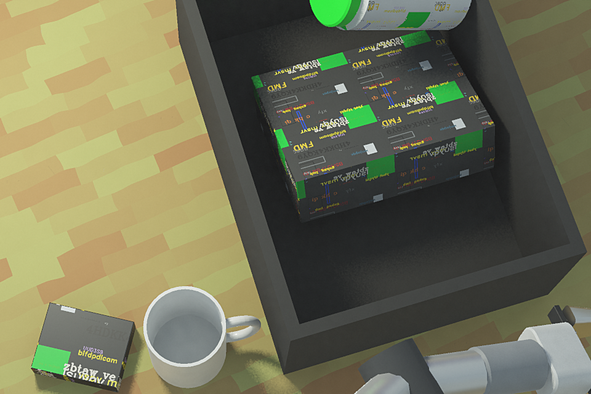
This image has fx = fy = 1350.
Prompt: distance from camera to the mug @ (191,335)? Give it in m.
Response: It's about 1.43 m away.

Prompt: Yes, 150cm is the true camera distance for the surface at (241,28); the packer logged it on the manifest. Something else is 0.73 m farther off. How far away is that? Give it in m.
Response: It works out to 2.23 m.

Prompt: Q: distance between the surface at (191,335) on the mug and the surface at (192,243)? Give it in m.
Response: Straight line: 0.1 m.

